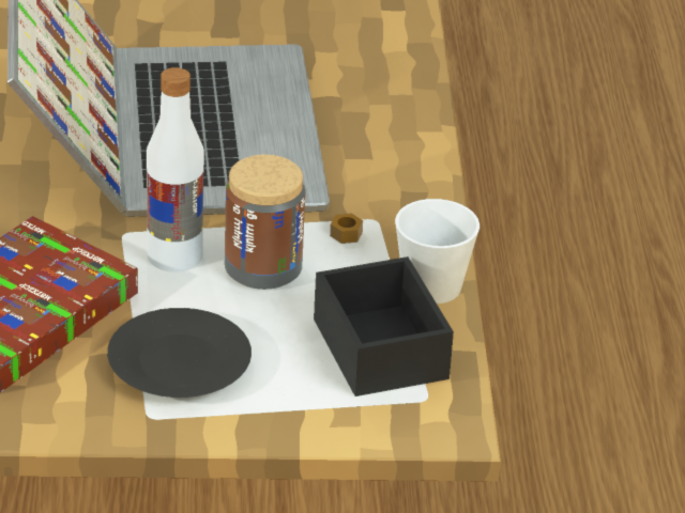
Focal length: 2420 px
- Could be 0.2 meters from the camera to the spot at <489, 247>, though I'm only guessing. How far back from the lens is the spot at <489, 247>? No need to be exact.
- about 3.7 meters
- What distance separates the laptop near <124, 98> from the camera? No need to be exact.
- about 2.9 meters
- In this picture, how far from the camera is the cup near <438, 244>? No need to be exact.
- about 2.6 meters
